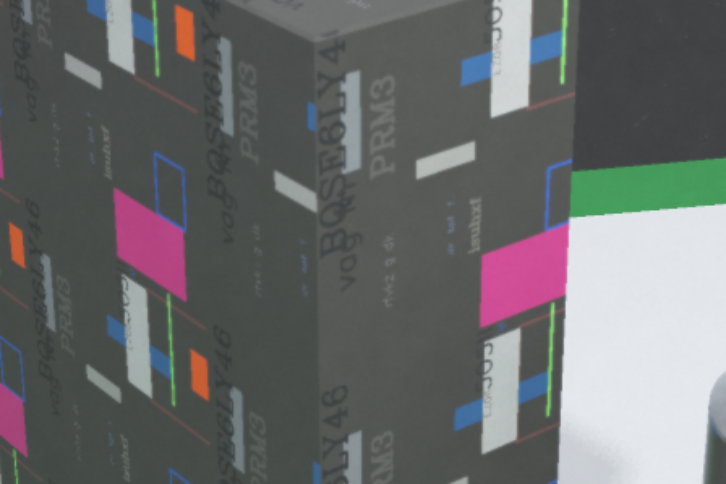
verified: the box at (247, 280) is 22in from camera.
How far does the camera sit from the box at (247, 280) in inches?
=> 22
